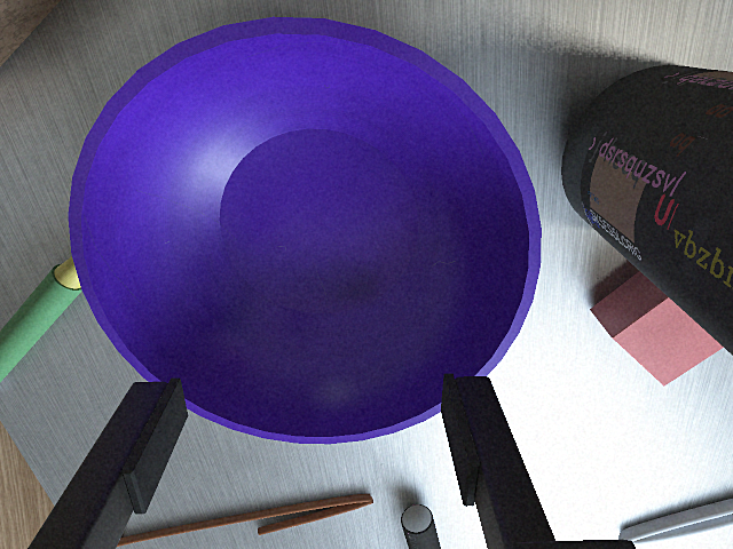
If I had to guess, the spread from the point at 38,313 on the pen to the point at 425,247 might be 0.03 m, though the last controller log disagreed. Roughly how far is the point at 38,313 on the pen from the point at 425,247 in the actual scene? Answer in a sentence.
The 3D distance between the point at 38,313 on the pen and the point at 425,247 comes to 0.128 m.

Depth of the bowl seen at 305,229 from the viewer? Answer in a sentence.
The bowl seen at 305,229 sits 0.15 m from the camera.

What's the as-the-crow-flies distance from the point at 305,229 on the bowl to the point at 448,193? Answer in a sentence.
Going straight from the point at 305,229 on the bowl to the point at 448,193 covers 0.045 m.

